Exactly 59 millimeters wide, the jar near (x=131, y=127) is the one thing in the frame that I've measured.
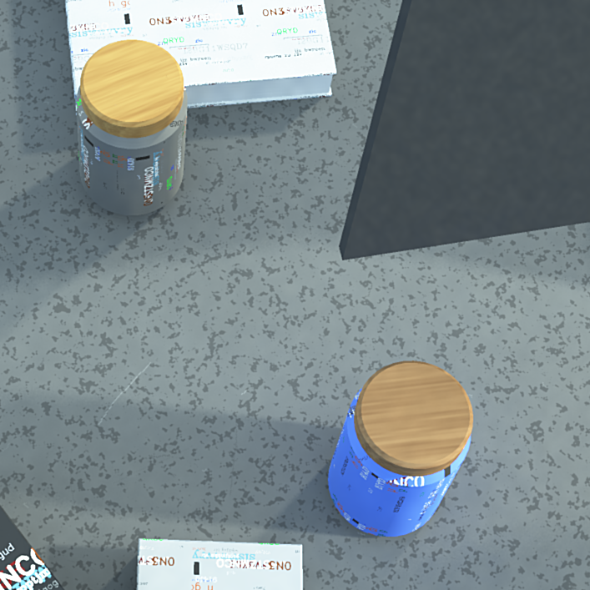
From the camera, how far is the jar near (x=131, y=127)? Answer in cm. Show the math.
Physical size = 5.9 cm (your figure)
Edge pixels: (78, 127), (185, 127)
Size in the image = 185 - 78 = 107 px
Focal length: about 1610 px
Distance from the camera = focal length * physical size / size in the image = 1610 * 5.9 / 107 = 88.8 cm
